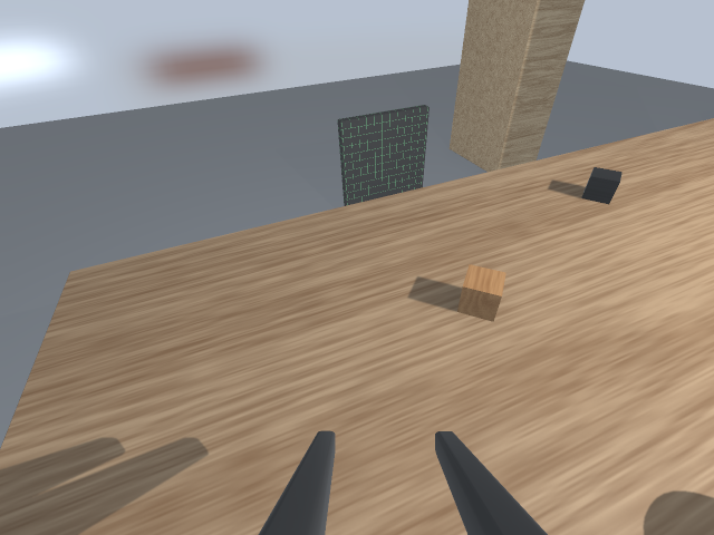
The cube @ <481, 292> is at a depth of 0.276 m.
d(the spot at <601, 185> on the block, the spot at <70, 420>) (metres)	0.567
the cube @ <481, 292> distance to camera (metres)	0.276
